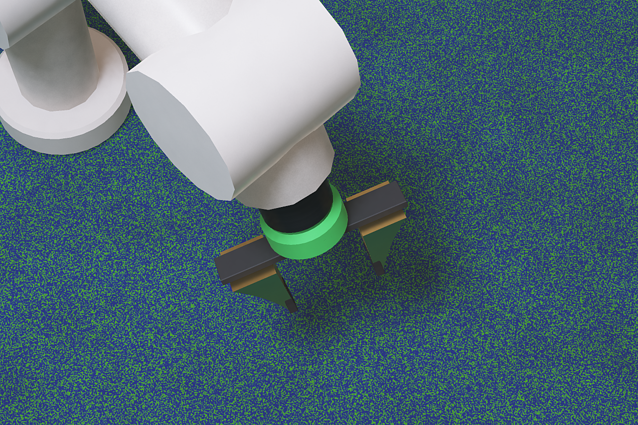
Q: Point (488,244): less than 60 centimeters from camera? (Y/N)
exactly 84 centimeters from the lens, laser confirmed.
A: N.
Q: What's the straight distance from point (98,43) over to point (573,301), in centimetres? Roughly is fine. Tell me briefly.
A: From point (98,43) to point (573,301) it is 40 centimeters.
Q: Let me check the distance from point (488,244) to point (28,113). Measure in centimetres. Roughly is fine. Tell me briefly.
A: Straight-line distance, point (488,244) to point (28,113): 35 centimeters.
